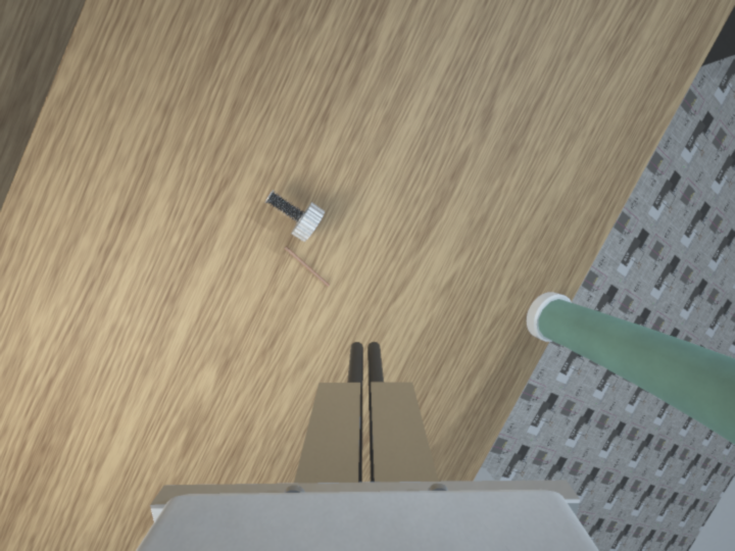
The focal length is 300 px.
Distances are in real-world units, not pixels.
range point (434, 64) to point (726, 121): 257.3 cm
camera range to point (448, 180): 44.6 cm
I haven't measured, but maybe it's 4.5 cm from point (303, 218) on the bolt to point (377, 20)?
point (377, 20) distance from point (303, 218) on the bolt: 27.2 cm
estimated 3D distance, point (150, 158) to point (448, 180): 38.7 cm
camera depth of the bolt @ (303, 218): 35.5 cm
